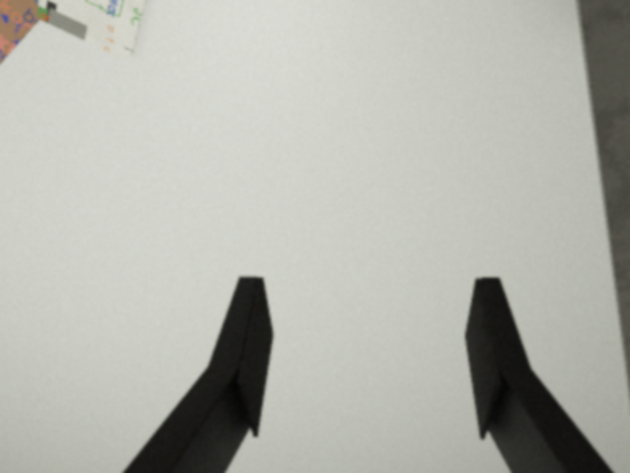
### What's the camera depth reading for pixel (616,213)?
Approx. 1.153 m

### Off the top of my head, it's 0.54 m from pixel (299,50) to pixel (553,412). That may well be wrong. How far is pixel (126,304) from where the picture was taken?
Approx. 0.448 m

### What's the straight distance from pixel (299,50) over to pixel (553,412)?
Approx. 0.257 m

